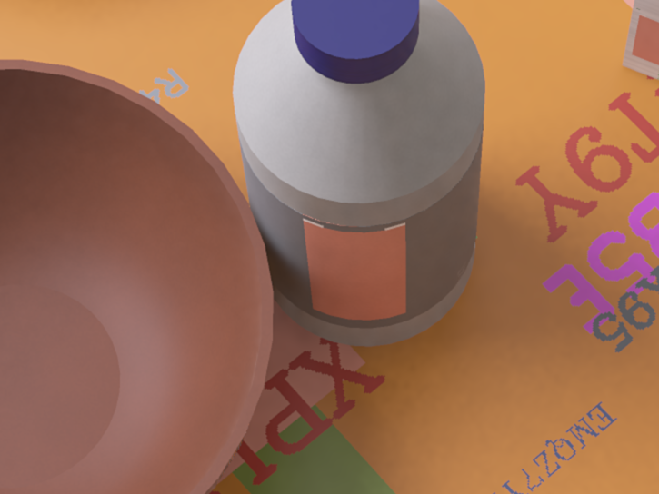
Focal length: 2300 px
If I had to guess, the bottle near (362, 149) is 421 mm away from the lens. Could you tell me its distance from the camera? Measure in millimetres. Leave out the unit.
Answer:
557
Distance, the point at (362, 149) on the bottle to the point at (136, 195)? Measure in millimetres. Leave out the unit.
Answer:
117
